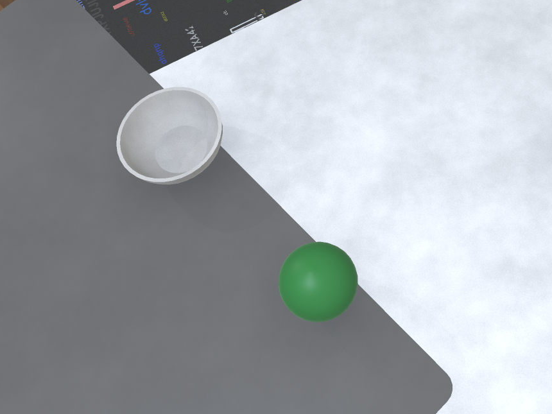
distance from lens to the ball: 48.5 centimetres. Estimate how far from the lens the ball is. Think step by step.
Depth ≈ 48.5 cm, as given
Answer: 48.5 cm
